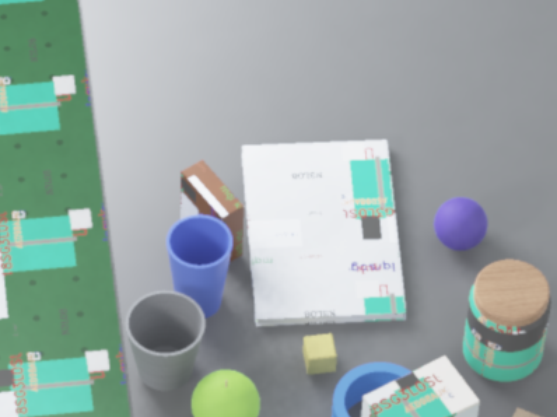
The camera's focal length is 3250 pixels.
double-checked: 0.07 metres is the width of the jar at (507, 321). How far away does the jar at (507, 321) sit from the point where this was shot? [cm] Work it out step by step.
True span ≈ 7.0 cm (as stated)
Endpoints: (468, 314), (547, 327)
Span in the image = √((547 - 468)² + (327 - 314)²) = 80 px
Depth = focal length × true span / span in the image = 3250 × 7.0 / 80 = 284.4 cm
